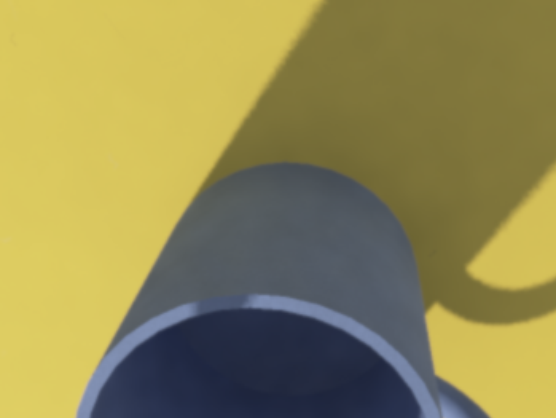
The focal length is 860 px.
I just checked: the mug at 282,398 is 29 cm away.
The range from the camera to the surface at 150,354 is 25.4 cm.
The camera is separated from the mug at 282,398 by 29 cm.
